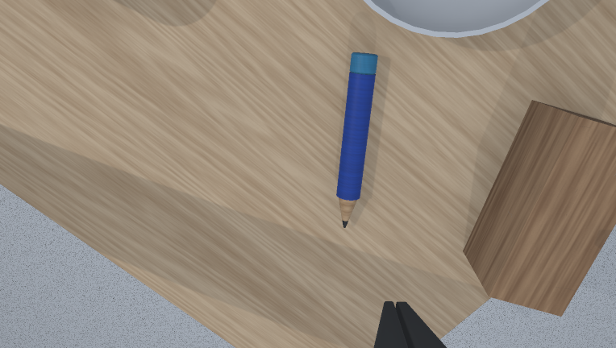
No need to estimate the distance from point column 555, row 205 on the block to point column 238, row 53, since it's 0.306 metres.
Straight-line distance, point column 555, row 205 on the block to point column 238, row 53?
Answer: 0.306 metres
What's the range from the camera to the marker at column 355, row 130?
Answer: 0.391 metres
